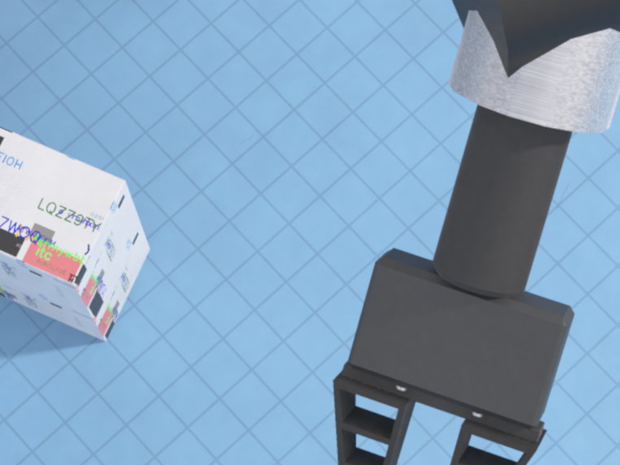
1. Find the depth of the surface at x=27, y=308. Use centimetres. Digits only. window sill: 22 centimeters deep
115.1
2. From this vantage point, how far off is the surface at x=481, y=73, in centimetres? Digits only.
76.9
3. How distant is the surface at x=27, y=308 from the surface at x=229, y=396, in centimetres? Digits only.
13.1
